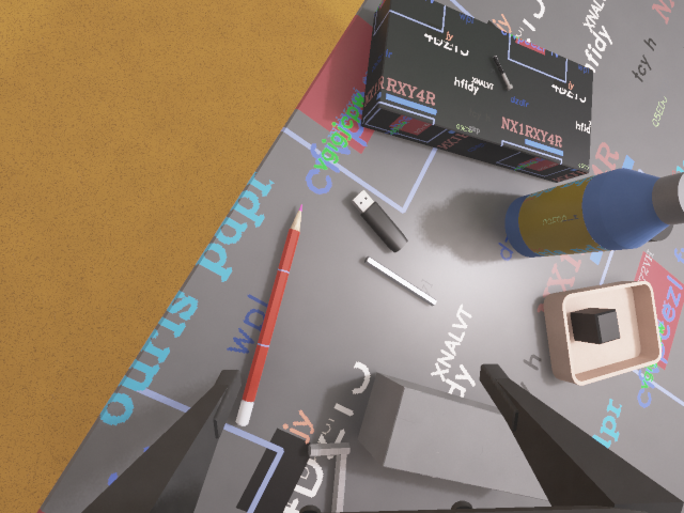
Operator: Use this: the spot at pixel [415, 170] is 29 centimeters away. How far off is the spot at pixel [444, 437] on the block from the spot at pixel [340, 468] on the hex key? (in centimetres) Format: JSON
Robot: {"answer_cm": 7}
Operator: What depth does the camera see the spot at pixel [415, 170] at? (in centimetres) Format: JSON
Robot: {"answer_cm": 29}
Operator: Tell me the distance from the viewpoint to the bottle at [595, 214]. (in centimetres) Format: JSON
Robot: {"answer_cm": 24}
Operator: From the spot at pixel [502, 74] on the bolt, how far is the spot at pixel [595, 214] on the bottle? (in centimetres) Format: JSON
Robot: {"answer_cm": 13}
